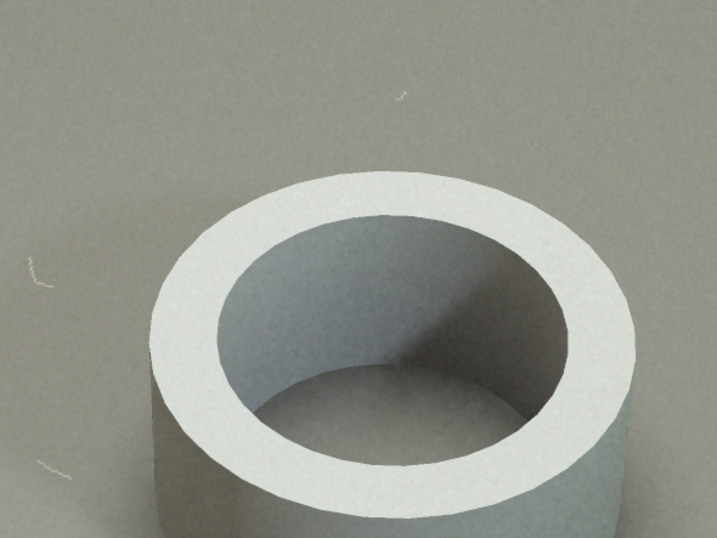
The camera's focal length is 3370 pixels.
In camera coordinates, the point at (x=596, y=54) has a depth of 86.9 centimeters.
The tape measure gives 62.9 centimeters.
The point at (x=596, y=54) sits 62.9 centimeters from the camera.
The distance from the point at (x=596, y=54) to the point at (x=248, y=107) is 6.6 centimeters.
